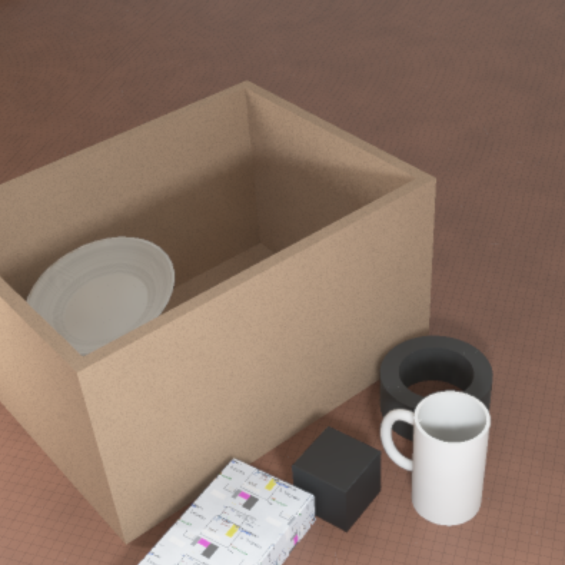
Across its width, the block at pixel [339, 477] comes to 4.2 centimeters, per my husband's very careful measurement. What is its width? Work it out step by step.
Real size ≈ 4.2 cm (your figure)
So the width is 4.2 cm.
